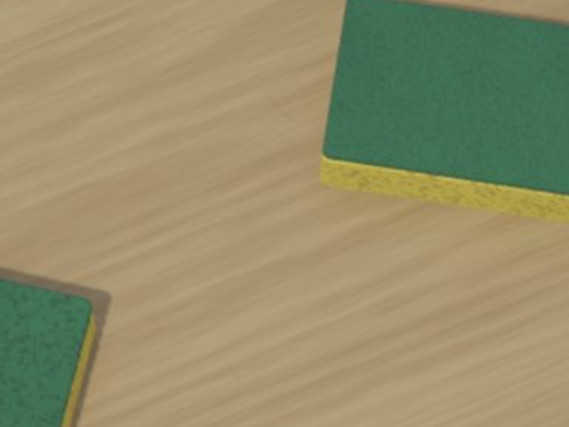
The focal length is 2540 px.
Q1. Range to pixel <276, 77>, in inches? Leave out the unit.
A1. 41.1

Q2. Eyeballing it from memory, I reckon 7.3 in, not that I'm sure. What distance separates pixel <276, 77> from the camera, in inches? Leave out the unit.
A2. 41.1

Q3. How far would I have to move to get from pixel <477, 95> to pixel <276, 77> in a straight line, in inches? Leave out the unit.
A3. 3.5

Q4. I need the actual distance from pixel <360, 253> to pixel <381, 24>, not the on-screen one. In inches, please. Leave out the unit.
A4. 3.6

